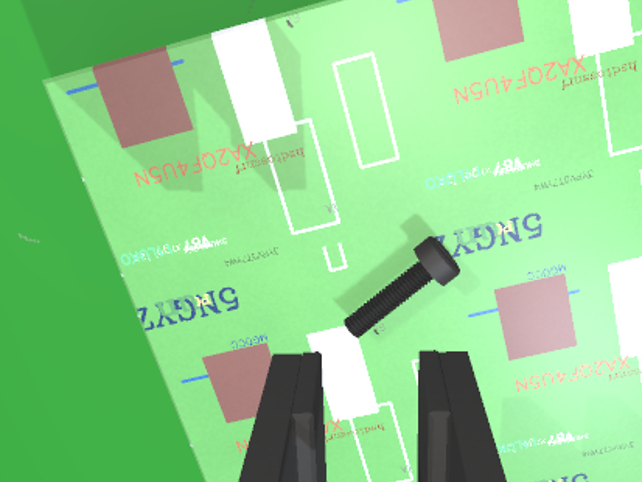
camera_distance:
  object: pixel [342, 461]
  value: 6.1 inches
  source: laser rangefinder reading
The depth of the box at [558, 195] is 5.2 inches.
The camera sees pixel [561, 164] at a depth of 5.1 inches.
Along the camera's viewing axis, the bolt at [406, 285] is 5.2 inches out.
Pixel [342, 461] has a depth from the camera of 6.1 inches.
